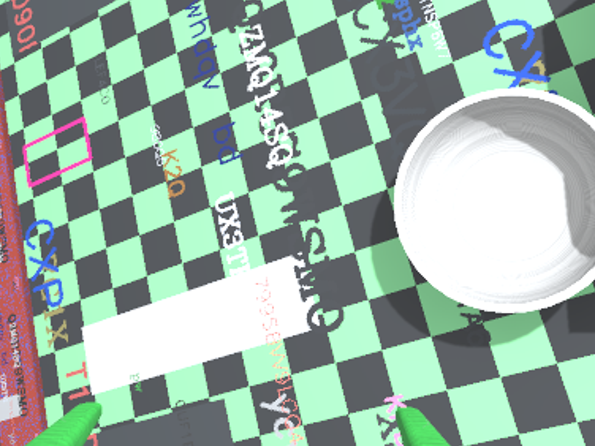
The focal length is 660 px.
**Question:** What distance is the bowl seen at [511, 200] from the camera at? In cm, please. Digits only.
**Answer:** 25.3

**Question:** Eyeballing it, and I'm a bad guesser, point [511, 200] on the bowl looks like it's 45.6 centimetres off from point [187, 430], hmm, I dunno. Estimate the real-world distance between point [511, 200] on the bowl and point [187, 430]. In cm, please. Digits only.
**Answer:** 17.6

